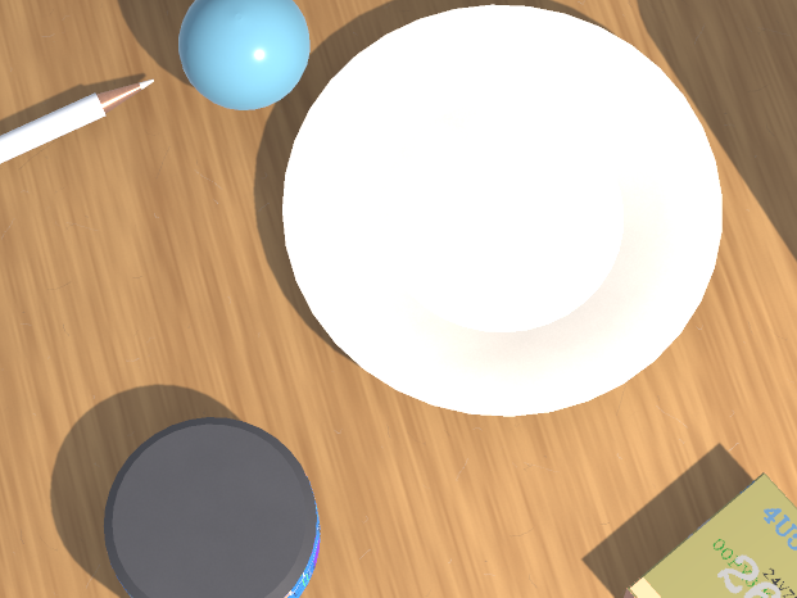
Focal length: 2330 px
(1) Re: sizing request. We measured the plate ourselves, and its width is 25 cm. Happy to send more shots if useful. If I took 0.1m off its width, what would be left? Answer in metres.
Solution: 0.15m
